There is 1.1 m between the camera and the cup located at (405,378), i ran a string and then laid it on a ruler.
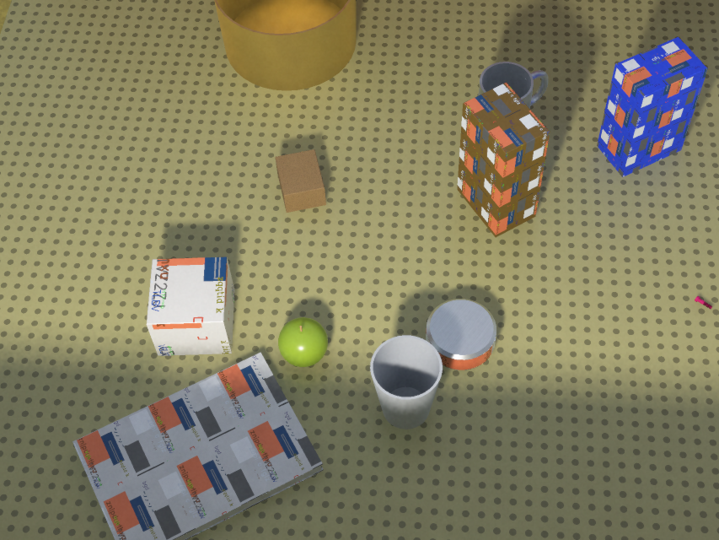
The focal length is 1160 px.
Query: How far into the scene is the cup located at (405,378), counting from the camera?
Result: 1.1 m
